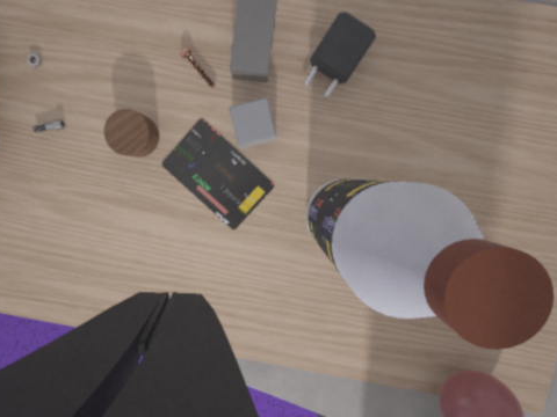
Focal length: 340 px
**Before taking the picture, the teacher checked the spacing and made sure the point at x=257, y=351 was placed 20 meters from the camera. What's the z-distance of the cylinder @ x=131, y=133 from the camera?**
0.259 meters.

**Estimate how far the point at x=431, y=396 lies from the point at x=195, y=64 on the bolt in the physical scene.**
Roughly 0.354 meters.

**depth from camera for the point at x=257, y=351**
About 0.309 meters, going by the photo. Is 20 meters a typo?

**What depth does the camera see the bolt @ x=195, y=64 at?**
Roughly 0.276 meters from the viewpoint.

